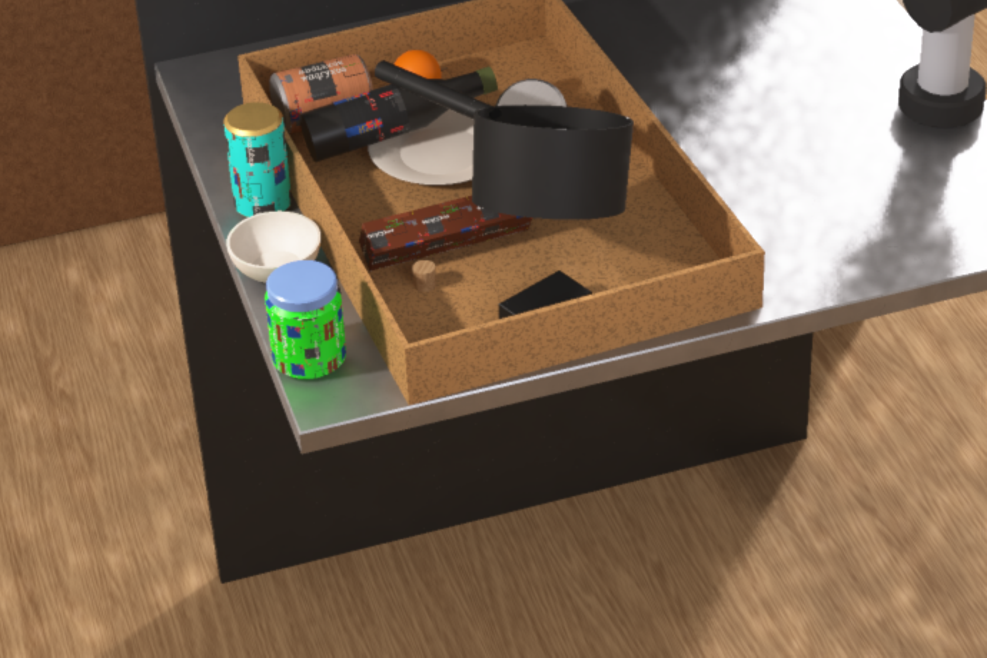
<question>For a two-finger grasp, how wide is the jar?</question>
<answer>0.08 meters</answer>
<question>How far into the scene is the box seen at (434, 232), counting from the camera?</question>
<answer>2.6 meters</answer>
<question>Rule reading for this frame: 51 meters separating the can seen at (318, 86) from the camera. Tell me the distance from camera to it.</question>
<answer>About 2.81 meters, going by the photo. Is 51 meters a typo?</answer>
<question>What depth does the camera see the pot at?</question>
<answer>2.47 meters</answer>
